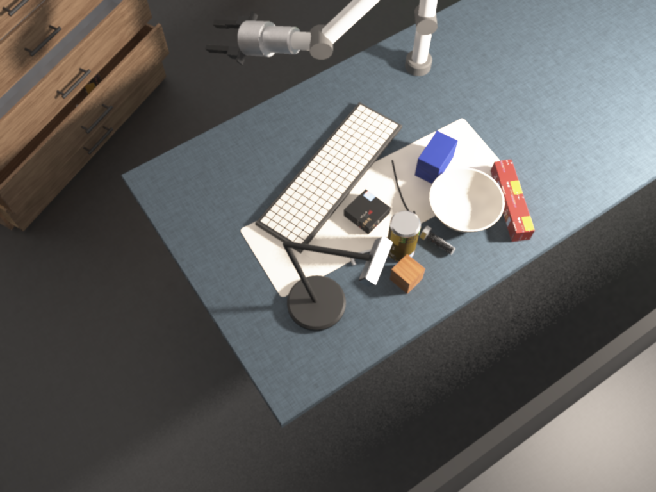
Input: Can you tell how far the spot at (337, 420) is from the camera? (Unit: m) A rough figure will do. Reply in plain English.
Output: 2 m, roughly.
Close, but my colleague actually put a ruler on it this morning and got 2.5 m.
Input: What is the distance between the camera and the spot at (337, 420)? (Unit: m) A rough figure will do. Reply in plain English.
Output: You said it's 2.5 m.
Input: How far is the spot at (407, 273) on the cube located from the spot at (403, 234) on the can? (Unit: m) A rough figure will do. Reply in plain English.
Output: 0.1 m
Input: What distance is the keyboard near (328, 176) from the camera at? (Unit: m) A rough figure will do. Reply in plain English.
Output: The depth is 2.1 m.
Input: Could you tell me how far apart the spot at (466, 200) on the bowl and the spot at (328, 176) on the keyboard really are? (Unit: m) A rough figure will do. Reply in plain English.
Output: I get 0.4 m.
